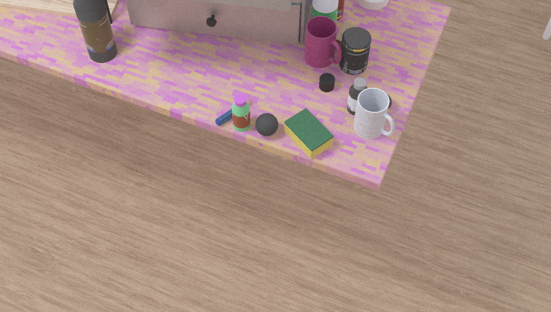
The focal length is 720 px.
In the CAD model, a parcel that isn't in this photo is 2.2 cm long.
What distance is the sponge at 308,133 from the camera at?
About 174 cm

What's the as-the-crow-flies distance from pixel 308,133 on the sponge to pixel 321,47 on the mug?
About 25 cm

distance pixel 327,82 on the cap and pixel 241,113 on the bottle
About 26 cm

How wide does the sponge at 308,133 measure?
About 8 cm

